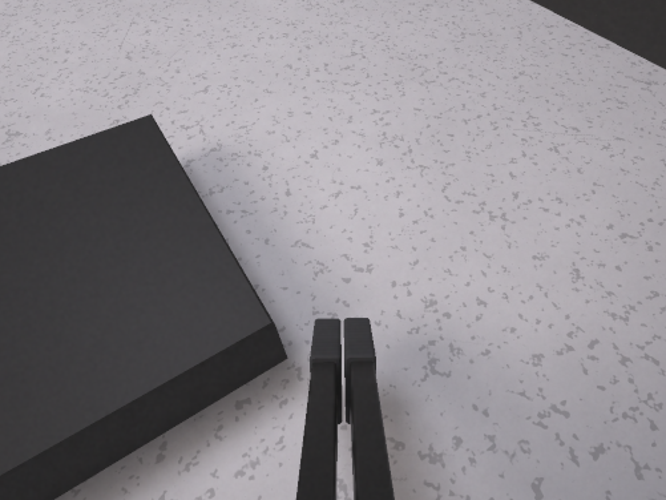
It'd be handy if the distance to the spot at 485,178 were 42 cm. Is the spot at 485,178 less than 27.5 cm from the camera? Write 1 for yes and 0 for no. 1
